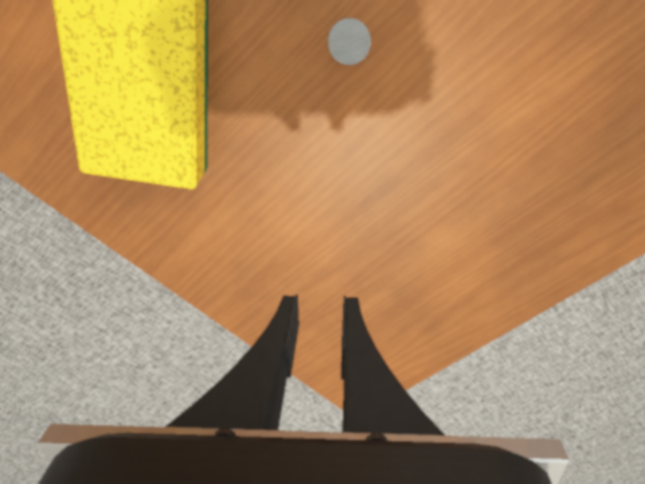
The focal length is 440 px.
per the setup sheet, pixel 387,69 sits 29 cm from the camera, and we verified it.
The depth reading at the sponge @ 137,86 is 27 cm.
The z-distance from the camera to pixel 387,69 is 29 cm.
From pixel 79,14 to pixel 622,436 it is 246 cm.
